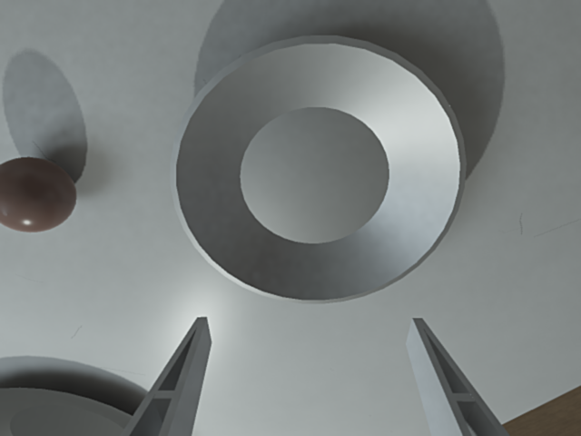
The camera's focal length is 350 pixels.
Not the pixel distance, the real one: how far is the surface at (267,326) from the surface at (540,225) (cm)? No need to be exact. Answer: 19
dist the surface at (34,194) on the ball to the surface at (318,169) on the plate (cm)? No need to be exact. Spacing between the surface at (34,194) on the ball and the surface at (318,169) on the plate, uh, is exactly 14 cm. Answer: 14
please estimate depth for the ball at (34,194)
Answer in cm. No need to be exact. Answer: 17
